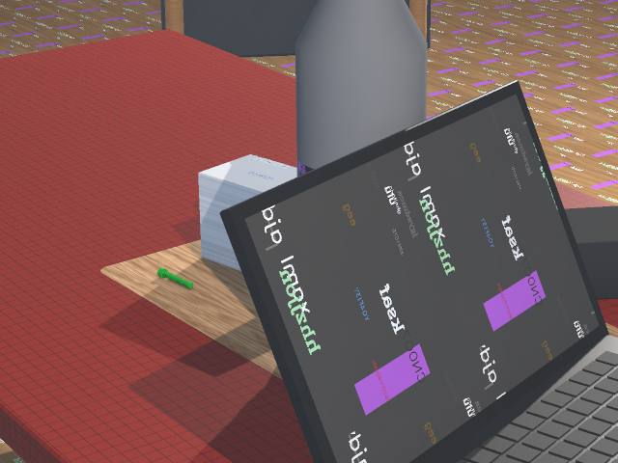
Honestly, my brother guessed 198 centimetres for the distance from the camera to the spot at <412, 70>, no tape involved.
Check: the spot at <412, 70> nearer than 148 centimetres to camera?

Yes.

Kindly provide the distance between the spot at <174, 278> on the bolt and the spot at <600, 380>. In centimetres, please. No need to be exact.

About 36 centimetres, straight-line.

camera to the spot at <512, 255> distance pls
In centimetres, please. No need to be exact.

Roughly 109 centimetres.

